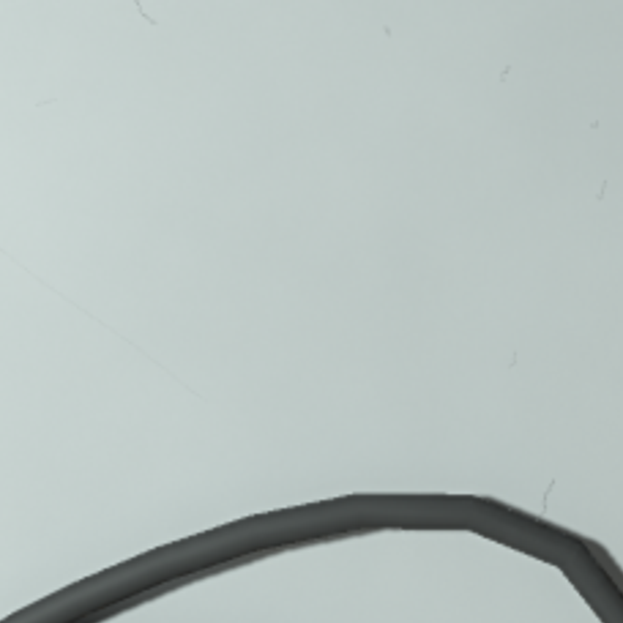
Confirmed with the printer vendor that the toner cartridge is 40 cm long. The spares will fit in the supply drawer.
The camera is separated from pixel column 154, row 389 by 20 cm.
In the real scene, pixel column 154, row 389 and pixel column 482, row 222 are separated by 6 cm, point to point.
